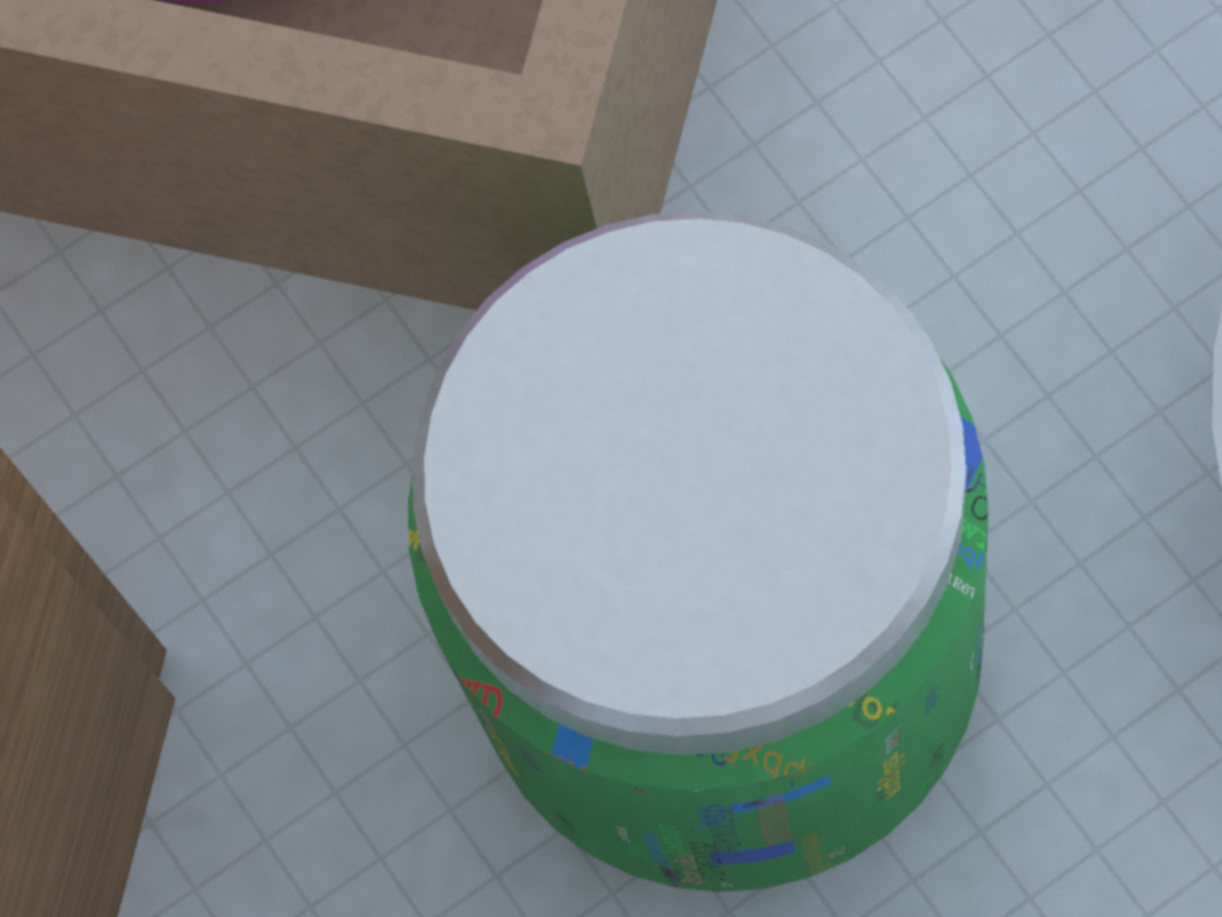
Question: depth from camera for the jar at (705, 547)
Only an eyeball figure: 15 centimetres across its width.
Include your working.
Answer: Actual size ≈ 8.2 cm
Edges: (408, 540), (986, 561)
Size in pixels = √((986 − 408)² + (561 − 540)²) = 578 px
Focal length ≈ 3360 px
Distance = focal length × actual size ÷ size in pixels = 3360 × 8.2 ÷ 578 = 47.7 cm
